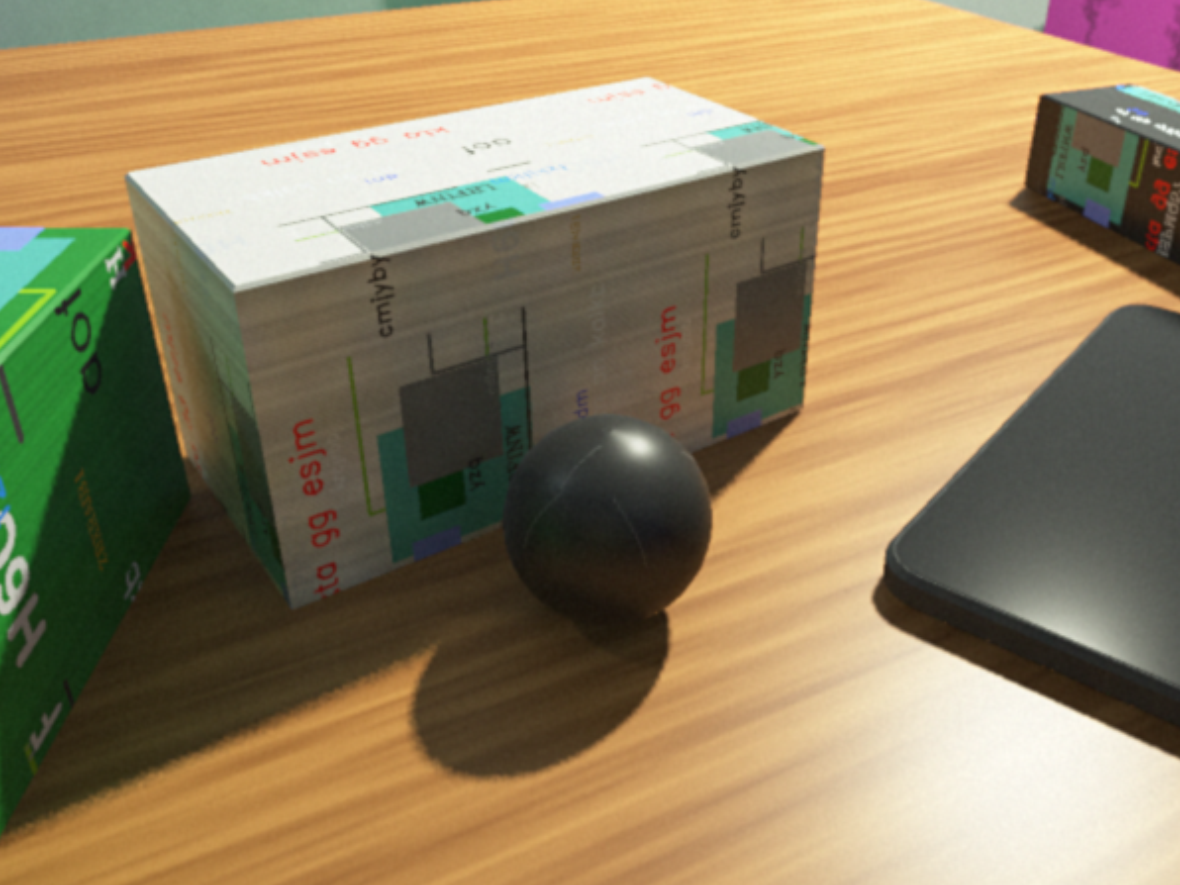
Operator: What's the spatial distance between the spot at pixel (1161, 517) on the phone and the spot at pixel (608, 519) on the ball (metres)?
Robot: About 0.121 metres, straight-line.
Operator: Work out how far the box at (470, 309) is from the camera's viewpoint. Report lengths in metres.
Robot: Somewhere near 0.224 metres.
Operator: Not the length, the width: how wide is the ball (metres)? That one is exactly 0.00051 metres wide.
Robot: Roughly 0.038 metres. The 0.00051 metres figure must have the wrong number or unit.
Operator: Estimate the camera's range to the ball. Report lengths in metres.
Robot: Maybe 0.203 metres.
